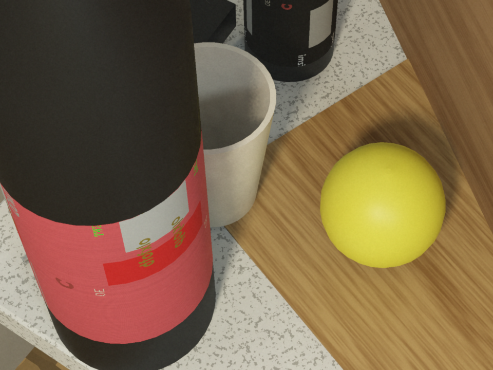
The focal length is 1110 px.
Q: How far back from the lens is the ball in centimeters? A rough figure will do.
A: Approx. 56 centimeters.
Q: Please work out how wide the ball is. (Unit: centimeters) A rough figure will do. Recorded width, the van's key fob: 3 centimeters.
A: Approx. 6 centimeters.
